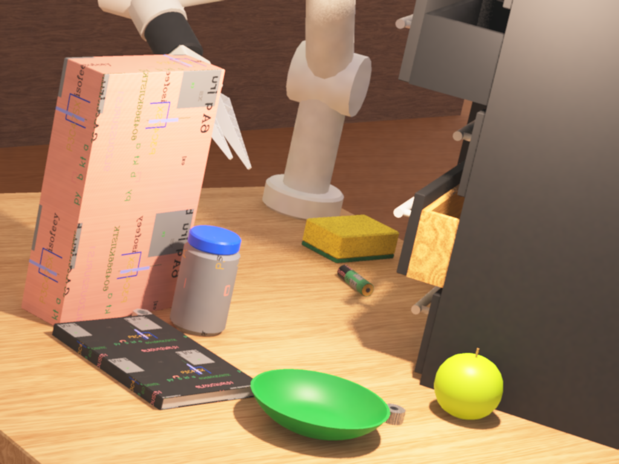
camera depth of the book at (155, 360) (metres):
1.9
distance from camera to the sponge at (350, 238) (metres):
2.4
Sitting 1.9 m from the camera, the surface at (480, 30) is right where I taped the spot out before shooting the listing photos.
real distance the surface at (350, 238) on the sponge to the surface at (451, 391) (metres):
0.49
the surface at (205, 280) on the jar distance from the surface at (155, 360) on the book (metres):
0.14
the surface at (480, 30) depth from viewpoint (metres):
1.9
